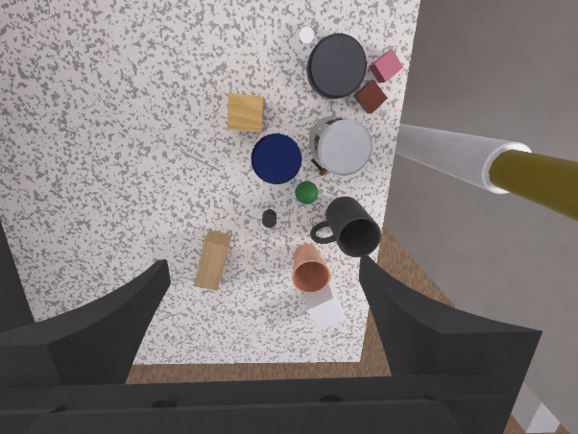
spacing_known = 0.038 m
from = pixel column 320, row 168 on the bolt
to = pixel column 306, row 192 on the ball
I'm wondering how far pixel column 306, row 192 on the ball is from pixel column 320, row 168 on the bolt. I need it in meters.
0.038
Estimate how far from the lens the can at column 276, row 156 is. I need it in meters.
0.273
